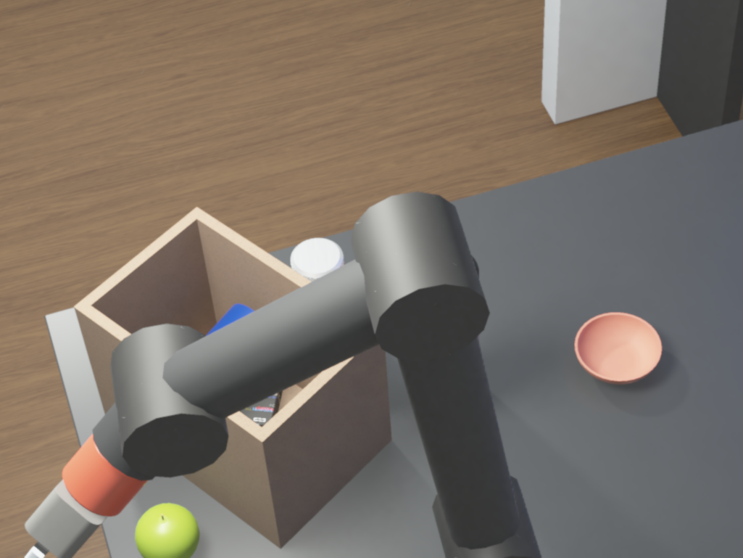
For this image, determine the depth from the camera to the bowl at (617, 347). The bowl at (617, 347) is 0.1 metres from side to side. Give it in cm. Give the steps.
Real size = 10.0 cm, as given
Edge pixels: (575, 348), (661, 348)
Size in the image = 661 − 575 = 86 px
Focal length ≈ 1710 px
Distance from the camera = focal length × real size ÷ size in the image = 1710 × 10.0 ÷ 86 = 198.8 cm
